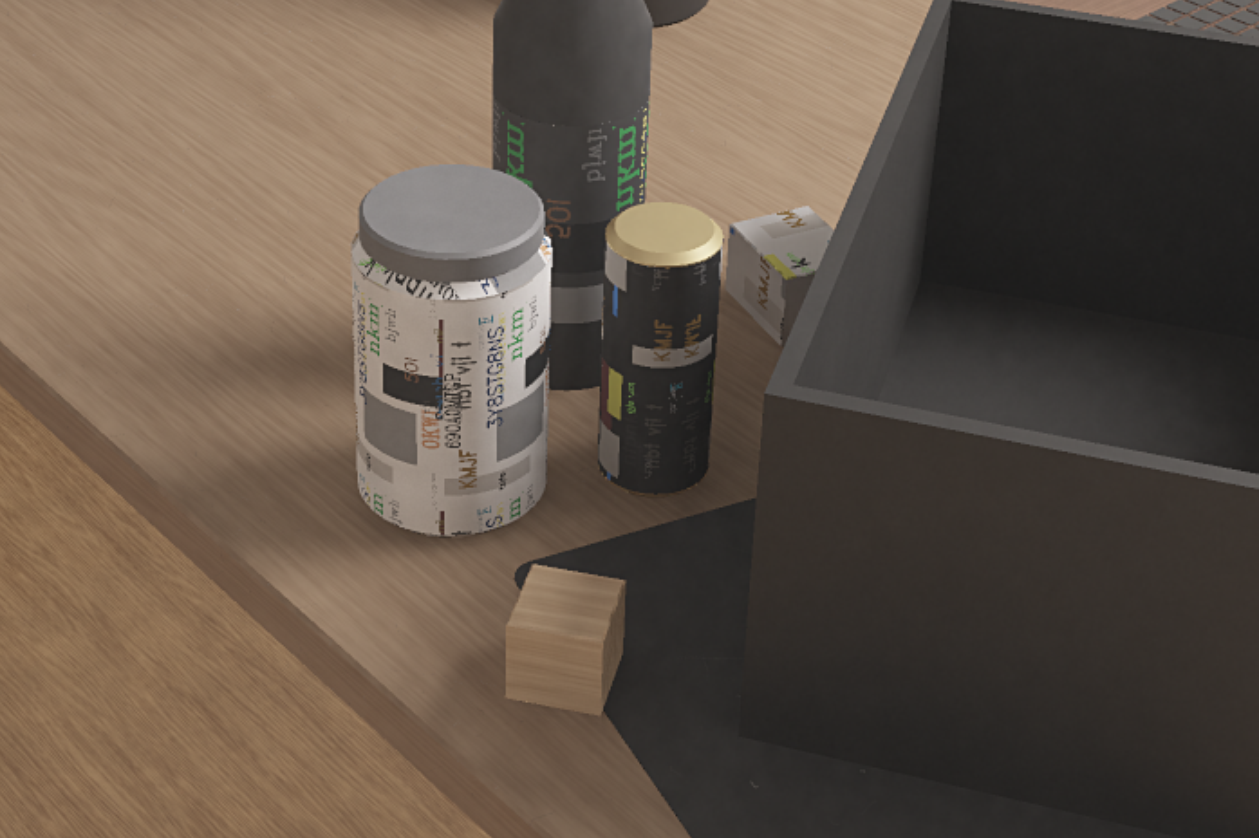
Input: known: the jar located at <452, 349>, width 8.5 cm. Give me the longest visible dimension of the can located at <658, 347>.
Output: 13.8 cm
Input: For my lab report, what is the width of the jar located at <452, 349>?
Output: 8.5 cm
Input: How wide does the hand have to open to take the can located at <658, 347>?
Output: 5.1 cm
